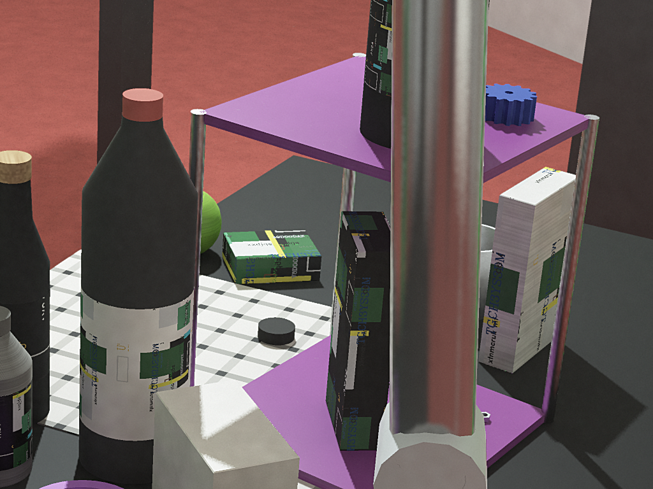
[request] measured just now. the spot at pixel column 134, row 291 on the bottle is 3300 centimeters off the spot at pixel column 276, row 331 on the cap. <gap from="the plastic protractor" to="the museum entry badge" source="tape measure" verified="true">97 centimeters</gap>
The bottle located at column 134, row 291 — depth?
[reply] 117.9 centimeters
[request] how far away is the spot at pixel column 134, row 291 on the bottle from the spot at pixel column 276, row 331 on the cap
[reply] About 32.5 centimeters, going by the photo. Is 3300 centimeters a typo?
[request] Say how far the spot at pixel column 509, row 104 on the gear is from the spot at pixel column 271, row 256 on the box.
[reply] 43.9 centimeters
